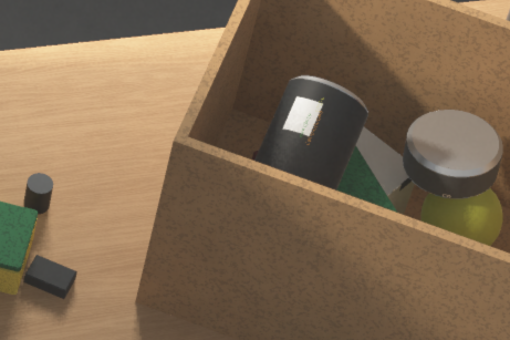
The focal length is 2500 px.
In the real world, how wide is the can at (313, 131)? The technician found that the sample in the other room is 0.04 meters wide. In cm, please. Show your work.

Depth: about 211.3 cm
Edges: (274, 113), (354, 147)
Apparent span = sqrt((354 - 274)^2 + (147 - 113)^2) = 87 px
True span = depth * apparent span / focal length = 211.3 * 87 / 2500 = 7.4 cm
